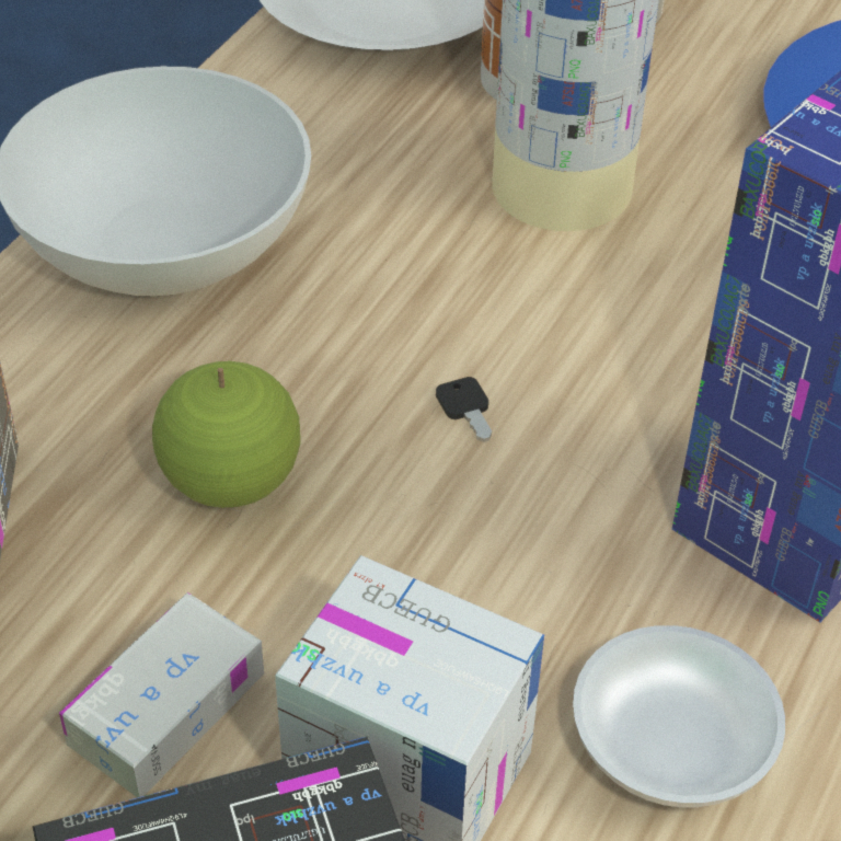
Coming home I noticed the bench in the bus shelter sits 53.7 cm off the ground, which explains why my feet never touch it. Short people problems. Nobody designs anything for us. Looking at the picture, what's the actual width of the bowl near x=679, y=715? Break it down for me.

Depth ≈ 66.7 cm
Opposite edges: (575, 716), (784, 716)
Apparent size = 784 − 575 = 209 px
Focal length ≈ 1700 px
Real size = depth × apparent size / focal length = 66.7 × 209 / 1700 = 8.2 cm
